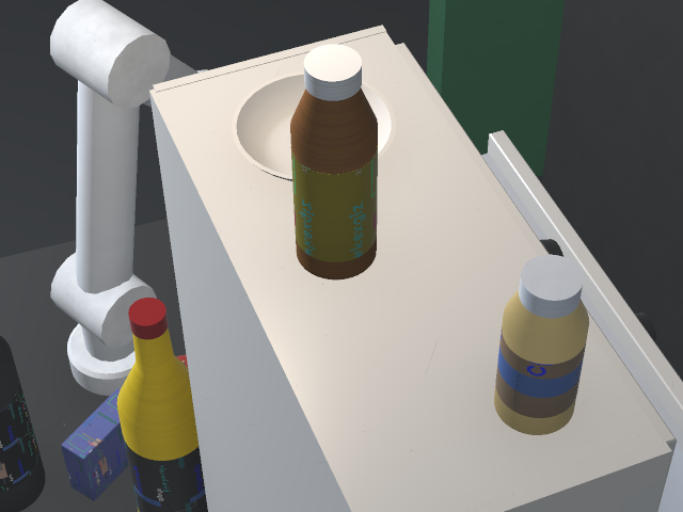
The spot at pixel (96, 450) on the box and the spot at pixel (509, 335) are 722 mm apart.
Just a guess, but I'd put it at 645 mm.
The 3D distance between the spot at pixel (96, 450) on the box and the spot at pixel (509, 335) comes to 722 mm.
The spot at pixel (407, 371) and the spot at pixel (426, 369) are 11 mm apart.
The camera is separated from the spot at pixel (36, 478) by 1385 mm.
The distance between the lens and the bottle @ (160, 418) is 1214 mm.
